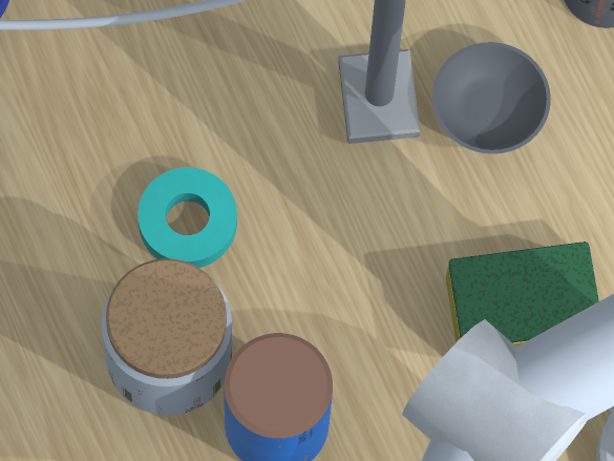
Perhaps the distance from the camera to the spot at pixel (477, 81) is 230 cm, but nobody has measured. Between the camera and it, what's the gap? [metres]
around 2.51 m
